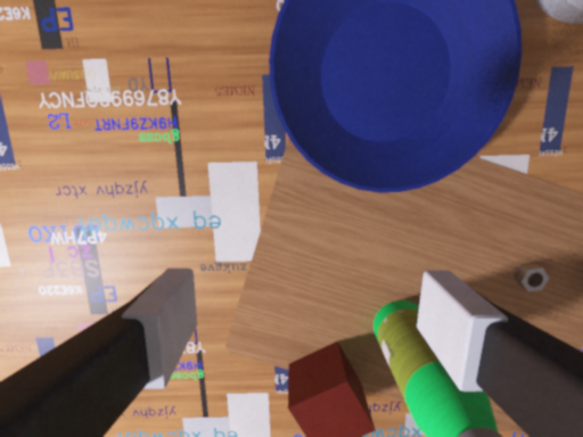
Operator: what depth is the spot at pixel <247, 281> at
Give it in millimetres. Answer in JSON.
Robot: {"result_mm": 264}
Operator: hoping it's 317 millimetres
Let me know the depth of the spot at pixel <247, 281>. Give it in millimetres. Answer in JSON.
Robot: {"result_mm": 264}
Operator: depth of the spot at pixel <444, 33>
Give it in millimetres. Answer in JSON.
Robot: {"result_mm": 218}
